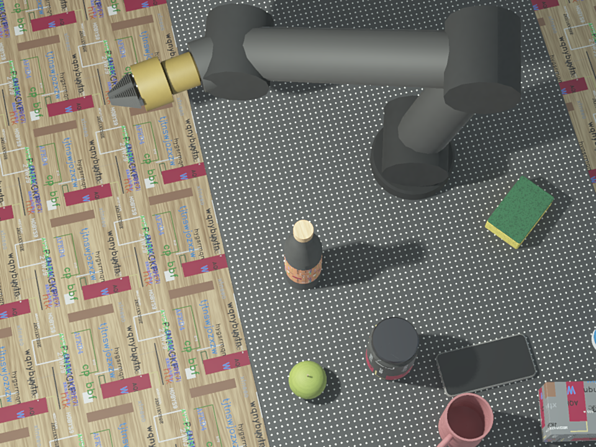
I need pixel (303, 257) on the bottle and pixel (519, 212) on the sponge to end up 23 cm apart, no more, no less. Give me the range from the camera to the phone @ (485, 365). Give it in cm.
205 cm
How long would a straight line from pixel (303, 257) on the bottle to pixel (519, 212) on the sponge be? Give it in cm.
40 cm
